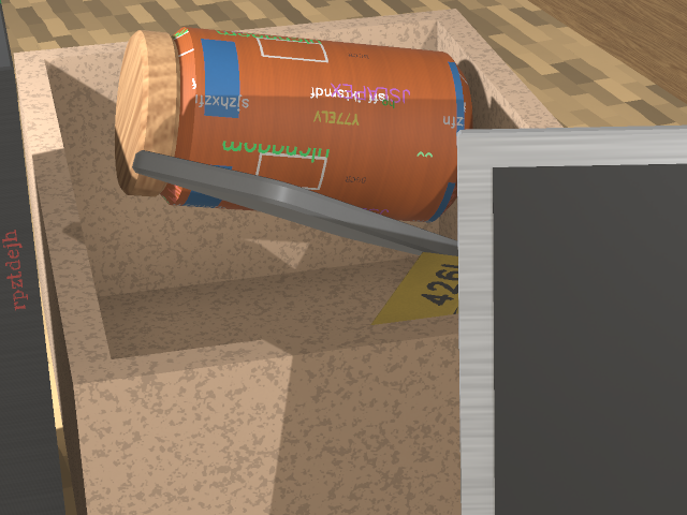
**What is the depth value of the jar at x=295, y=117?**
Close to 72.1cm.

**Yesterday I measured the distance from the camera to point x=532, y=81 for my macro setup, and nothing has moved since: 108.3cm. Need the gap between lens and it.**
The camera is 108.3cm from point x=532, y=81.

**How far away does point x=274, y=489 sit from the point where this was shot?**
The camera is 56cm from point x=274, y=489.

